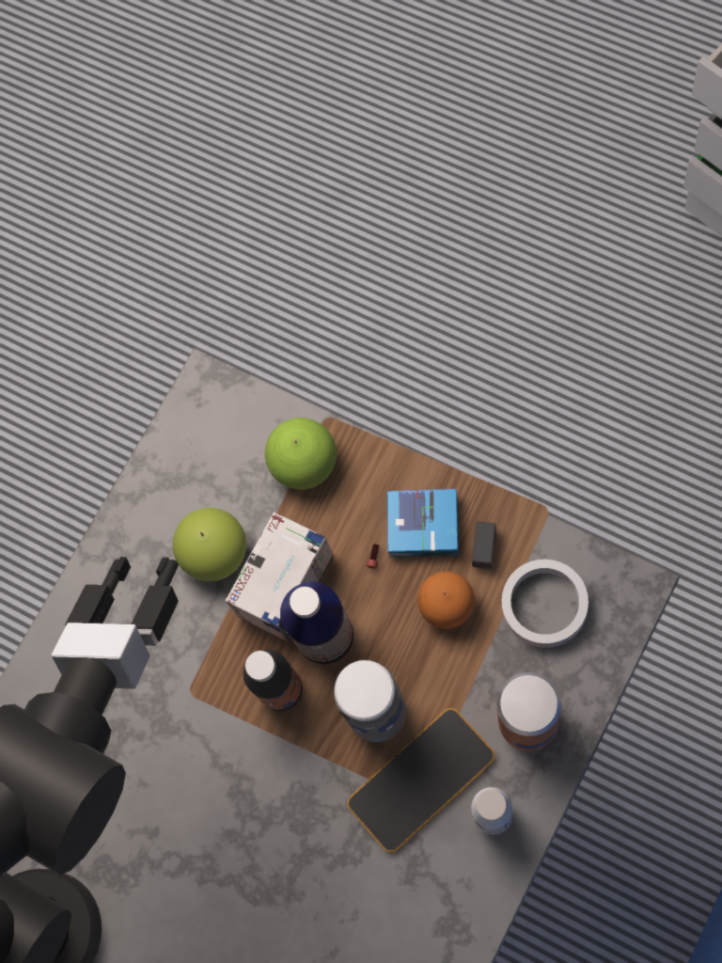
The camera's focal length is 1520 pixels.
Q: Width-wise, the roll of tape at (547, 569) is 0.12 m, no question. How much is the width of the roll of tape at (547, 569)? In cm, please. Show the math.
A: Physical size = 12.0 cm (your figure)
So the width is 12.0 cm.
